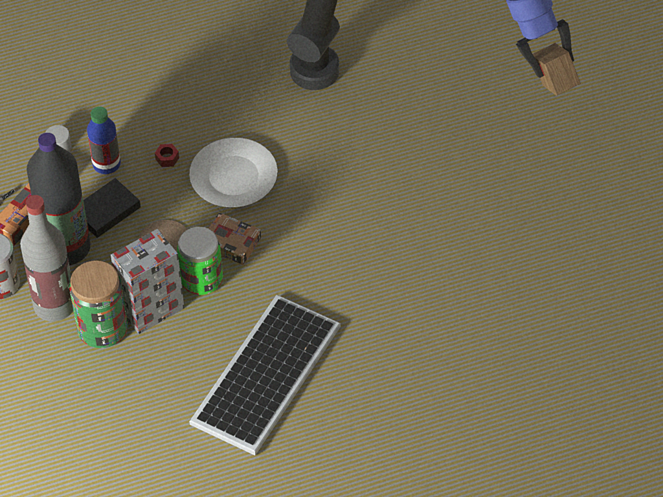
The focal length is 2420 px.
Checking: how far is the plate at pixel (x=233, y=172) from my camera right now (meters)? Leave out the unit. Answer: 4.47
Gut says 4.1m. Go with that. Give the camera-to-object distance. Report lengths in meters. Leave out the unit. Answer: 4.47
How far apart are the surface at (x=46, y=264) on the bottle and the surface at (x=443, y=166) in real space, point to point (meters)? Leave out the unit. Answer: 0.79
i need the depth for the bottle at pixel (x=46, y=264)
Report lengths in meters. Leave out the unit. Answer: 4.15
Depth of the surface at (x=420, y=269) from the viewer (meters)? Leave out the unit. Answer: 4.34
